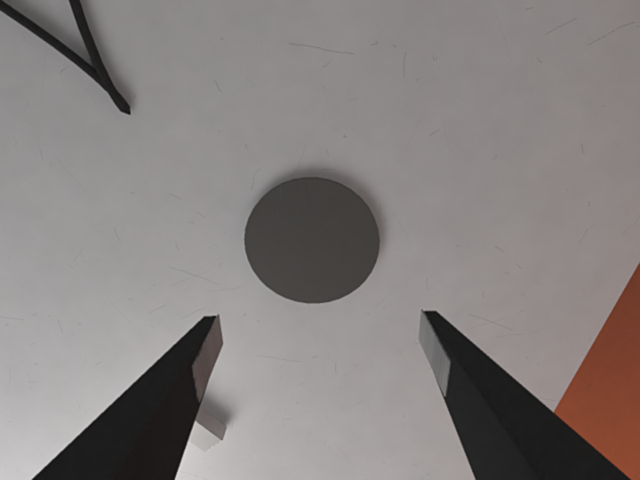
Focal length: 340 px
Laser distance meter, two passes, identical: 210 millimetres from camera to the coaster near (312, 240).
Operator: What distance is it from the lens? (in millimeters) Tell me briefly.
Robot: The camera sees the coaster near (312, 240) at a depth of 210 millimetres.
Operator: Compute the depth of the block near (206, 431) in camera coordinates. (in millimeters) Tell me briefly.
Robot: In camera coordinates, the block near (206, 431) has a depth of 264 millimetres.
